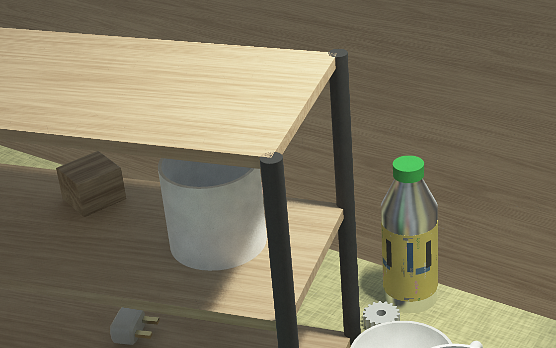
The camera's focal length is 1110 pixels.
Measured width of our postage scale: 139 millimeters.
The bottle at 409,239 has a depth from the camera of 1082 millimeters.
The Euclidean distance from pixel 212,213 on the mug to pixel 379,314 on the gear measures 282 millimeters.
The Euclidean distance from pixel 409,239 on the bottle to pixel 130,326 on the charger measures 286 millimeters.
